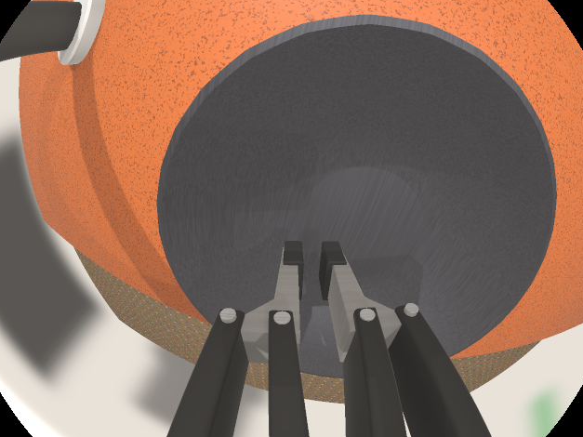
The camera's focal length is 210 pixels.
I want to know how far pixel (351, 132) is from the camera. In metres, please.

Depth: 0.088 m.

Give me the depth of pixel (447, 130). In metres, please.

Around 0.066 m.

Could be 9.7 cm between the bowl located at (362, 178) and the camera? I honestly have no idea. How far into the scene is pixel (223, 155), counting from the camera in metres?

0.081 m.

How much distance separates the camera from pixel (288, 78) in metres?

0.056 m from the camera.

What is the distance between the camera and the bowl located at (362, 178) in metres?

About 0.105 m.

